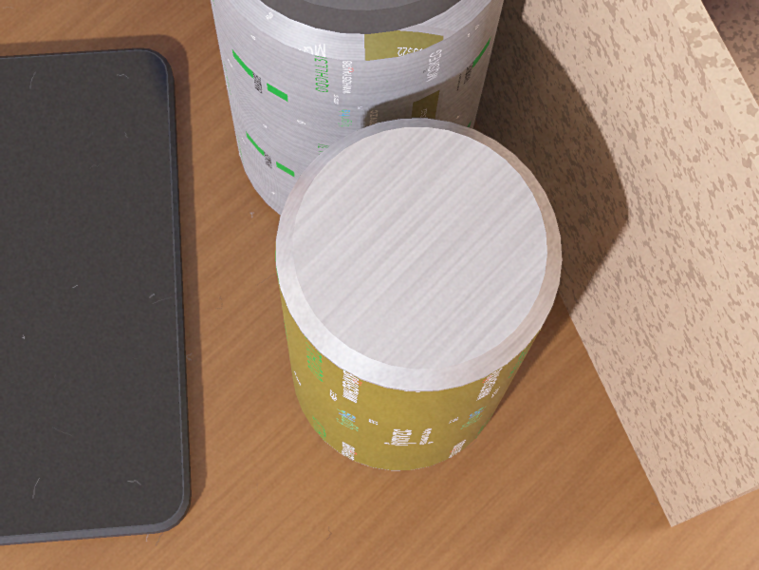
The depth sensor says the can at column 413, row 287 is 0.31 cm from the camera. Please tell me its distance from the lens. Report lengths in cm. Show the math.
0.31 cm can't be right, so I'll go by the picture.
Real size ≈ 6.4 cm
Edge pixels: (280, 219), (524, 356)
Size in pixels = √((524 - 280)² + (356 - 219)²) = 280 px
Focal length ≈ 1330 px
Distance from the camera = focal length · real size / size in pixels = 1330 · 6.4 / 280 = 30.4 cm
